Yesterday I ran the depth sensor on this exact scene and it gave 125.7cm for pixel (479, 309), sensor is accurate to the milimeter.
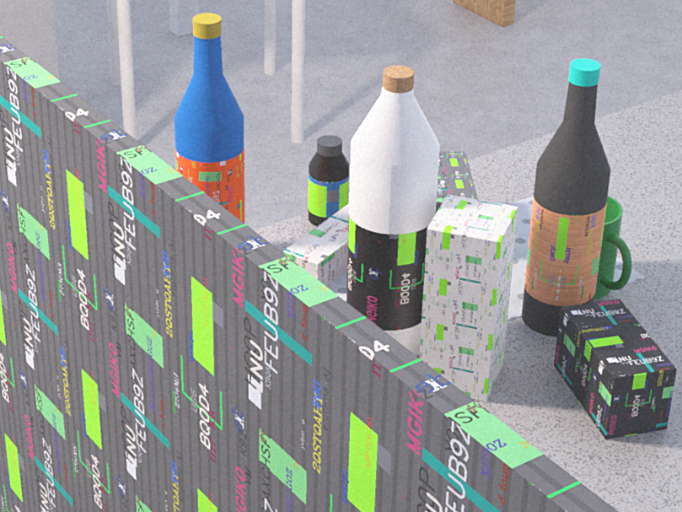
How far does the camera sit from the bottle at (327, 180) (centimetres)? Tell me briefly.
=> The depth is 151.5cm.
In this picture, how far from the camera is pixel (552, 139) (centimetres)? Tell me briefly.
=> The camera is 132cm from pixel (552, 139).
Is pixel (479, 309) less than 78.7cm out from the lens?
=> no
